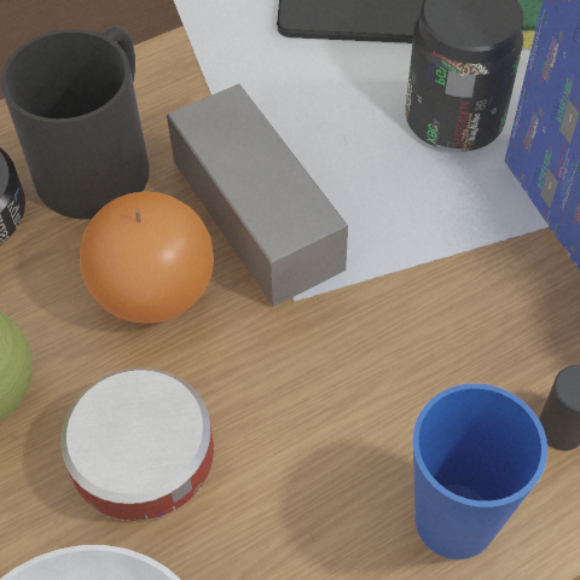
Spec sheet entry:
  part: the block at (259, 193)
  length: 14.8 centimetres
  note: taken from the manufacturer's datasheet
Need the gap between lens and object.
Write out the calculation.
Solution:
Actual size = 14.8 cm, as given
Edge pixels: (198, 101), (321, 282)
Apparent size = sqrt((321 - 198)**2 + (282 - 101)**2) = 219 px
Focal length ~ 1070 px
Distance from the camera = focal length * actual size / apparent size = 1070 * 14.8 / 219 = 72.3 cm
